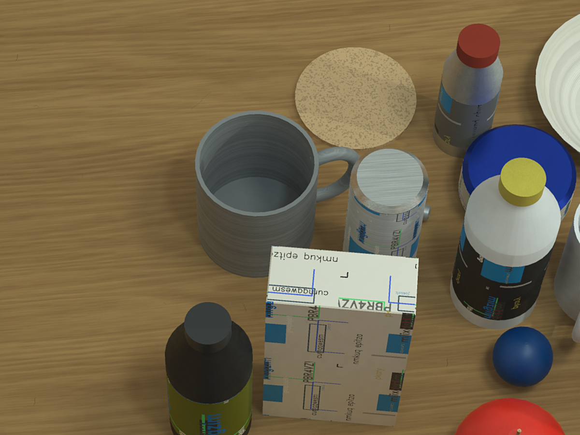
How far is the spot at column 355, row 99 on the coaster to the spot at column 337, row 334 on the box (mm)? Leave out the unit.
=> 301
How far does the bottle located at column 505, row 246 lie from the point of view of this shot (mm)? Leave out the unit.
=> 1240
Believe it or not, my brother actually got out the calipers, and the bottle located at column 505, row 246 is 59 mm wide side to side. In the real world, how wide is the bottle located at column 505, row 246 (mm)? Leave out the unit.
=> 59
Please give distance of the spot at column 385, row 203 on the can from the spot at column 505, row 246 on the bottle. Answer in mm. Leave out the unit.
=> 80
